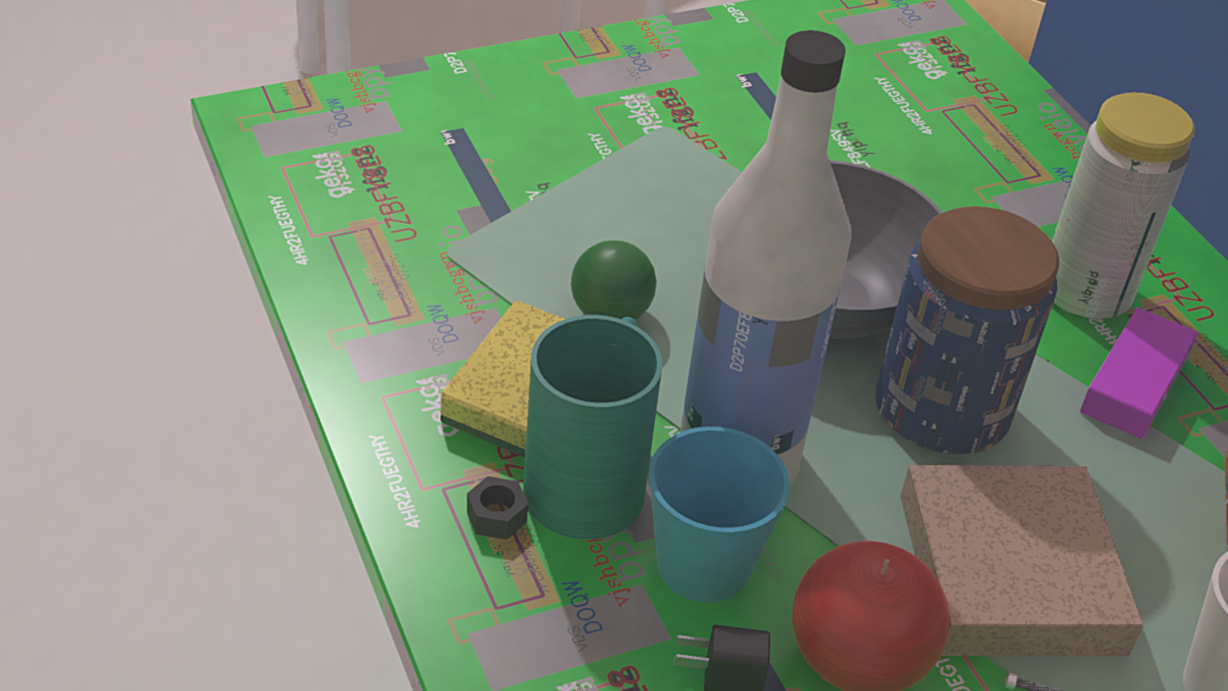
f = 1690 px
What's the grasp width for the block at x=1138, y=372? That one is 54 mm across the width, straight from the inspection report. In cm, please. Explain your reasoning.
Physical span = 5.4 cm (your figure)
No estimate is needed, so the answer is 5.4 cm.
